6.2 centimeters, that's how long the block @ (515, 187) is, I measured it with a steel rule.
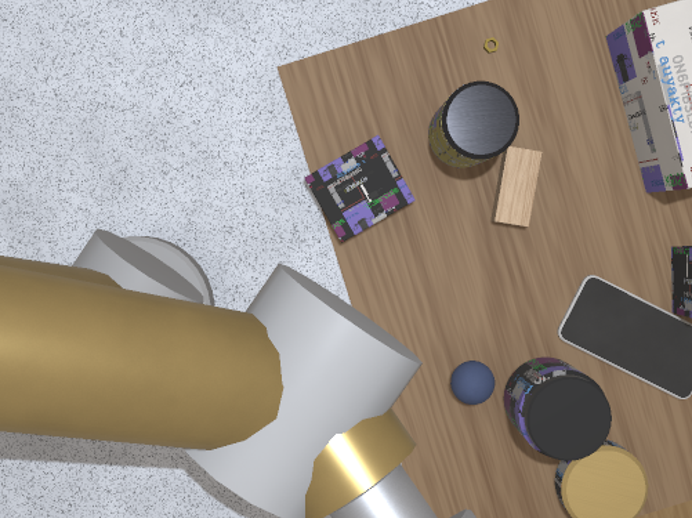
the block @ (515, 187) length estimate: 6.2 centimeters
